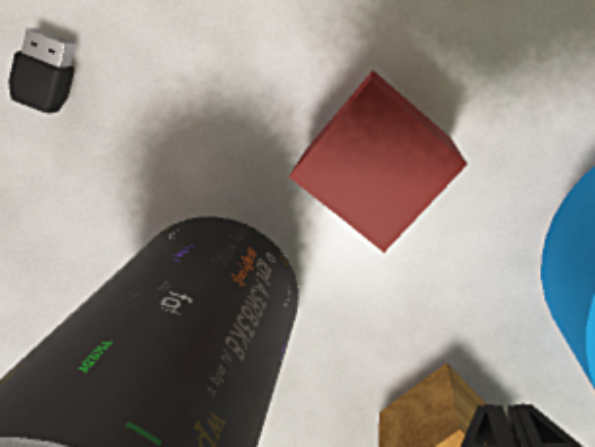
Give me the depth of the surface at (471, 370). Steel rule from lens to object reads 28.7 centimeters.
28.7 centimeters
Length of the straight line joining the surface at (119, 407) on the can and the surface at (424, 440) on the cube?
16.1 centimeters
